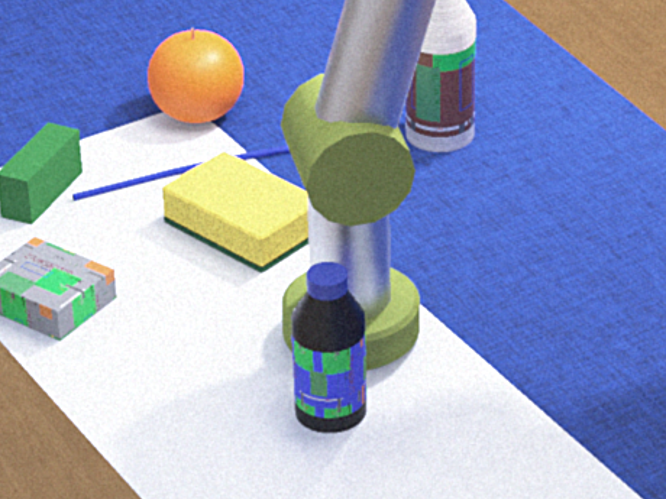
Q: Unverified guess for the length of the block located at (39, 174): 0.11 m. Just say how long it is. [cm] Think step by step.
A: Distance from the camera ≈ 207.6 cm
Edges: (0, 212), (78, 134)
Apparent span = √((78 − 0)² + (212 − 134)²) = 110 px
Focal length ≈ 2480 px
Real span = distance from the camera × apparent span / focal length = 207.6 × 110 / 2480 = 9.2 cm
